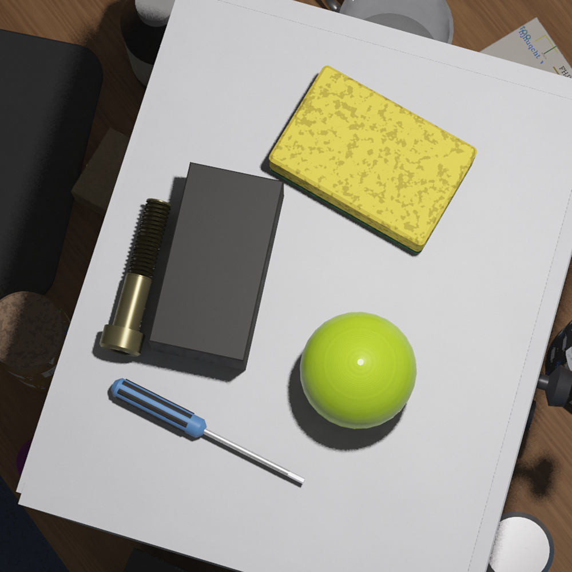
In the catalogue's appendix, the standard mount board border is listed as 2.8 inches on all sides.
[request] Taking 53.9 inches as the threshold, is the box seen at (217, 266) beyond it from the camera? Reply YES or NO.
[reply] NO
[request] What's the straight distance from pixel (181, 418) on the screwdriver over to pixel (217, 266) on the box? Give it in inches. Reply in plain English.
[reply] Between pixel (181, 418) on the screwdriver and pixel (217, 266) on the box, the distance is 3.6 inches.
